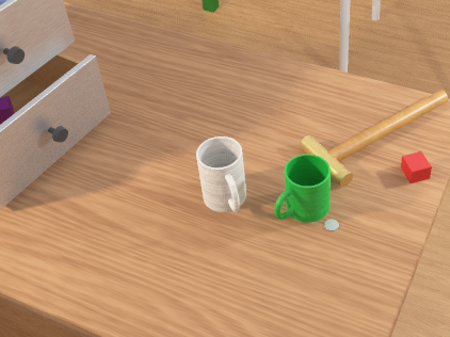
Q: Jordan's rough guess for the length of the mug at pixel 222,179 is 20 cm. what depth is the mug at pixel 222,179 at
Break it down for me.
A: True size ≈ 12.0 cm
Edges: (217, 136), (225, 212)
Apparent size = √((225 − 217)² + (212 − 136)²) = 76 px
Focal length ≈ 710 px
Depth = focal length × true size ÷ apparent size = 710 × 12.0 ÷ 76 = 112.1 cm
